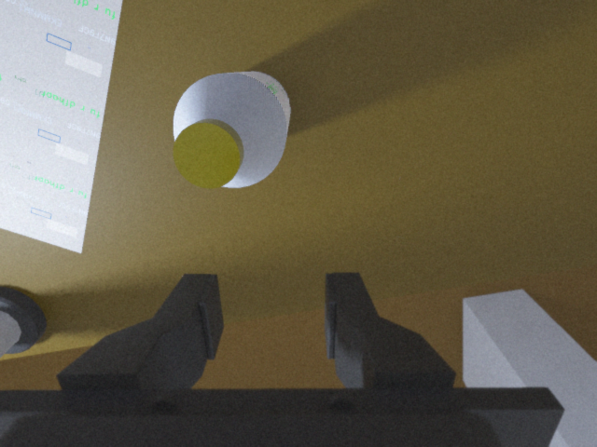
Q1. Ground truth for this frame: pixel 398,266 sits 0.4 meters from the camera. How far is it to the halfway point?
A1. 0.2 meters.

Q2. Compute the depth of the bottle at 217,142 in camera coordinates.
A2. 0.152 meters.

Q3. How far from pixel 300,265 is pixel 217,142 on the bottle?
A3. 0.264 meters.

